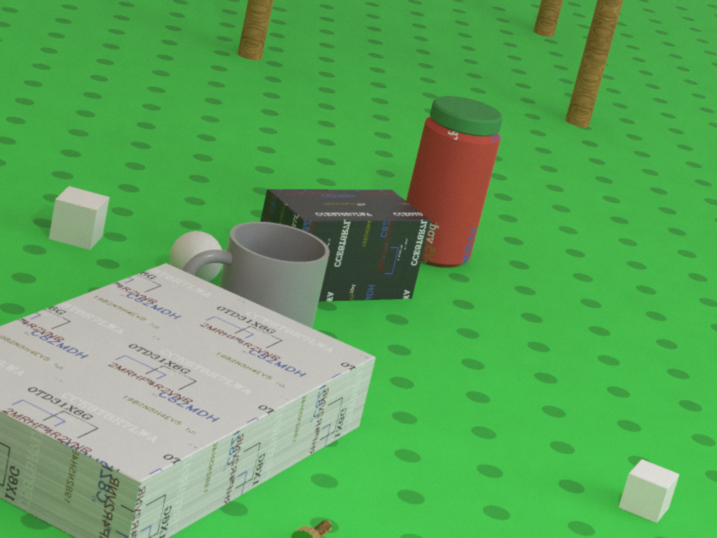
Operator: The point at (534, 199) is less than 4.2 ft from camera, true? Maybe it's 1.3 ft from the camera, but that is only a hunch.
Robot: No
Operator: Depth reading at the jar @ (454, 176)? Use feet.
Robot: Depth: 5.6 ft.
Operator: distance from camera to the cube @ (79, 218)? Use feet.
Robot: It's 5.2 ft away.
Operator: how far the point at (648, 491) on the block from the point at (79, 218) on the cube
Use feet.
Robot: It's about 1.7 ft.
